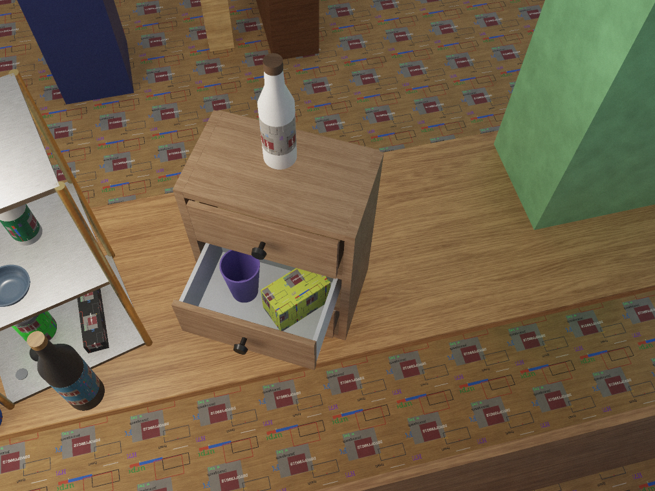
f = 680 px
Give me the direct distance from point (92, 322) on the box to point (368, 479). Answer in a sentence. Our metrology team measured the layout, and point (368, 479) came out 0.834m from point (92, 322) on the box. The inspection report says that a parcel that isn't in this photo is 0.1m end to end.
In the real scene, point (92, 322) on the box and point (368, 479) are separated by 0.834m, point to point.

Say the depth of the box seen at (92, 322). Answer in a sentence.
In camera coordinates, the box seen at (92, 322) has a depth of 1.801m.

